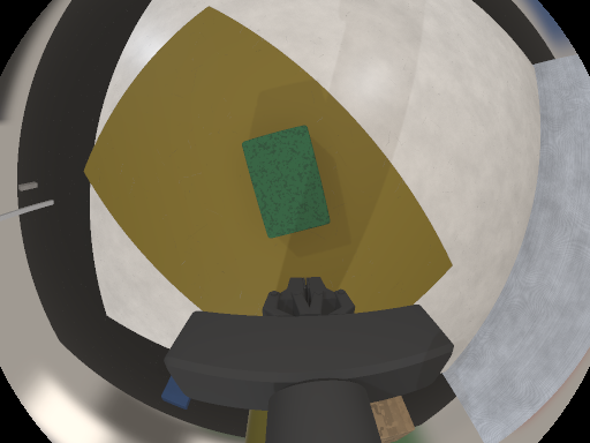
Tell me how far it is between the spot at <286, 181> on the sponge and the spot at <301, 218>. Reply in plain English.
A straight line from the spot at <286, 181> on the sponge to the spot at <301, 218> would be 4.2 centimetres long.
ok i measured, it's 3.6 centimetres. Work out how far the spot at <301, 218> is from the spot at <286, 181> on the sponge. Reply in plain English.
Measured in 3D, the distance from the spot at <286, 181> on the sponge to the spot at <301, 218> is 3.6 centimetres.
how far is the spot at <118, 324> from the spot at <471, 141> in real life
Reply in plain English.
Straight-line distance, the spot at <471, 141> to the spot at <118, 324>: 243.3 centimetres.
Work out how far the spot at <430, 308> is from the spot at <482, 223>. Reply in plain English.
A straight line from the spot at <430, 308> to the spot at <482, 223> would be 15.6 centimetres long.
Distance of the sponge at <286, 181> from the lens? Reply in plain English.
The range from the camera to the sponge at <286, 181> is 17.8 centimetres.
